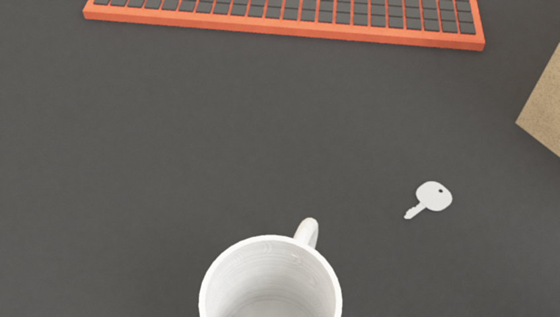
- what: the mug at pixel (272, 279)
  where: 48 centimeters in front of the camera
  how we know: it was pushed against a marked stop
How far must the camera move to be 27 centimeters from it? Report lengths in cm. 21 centimeters
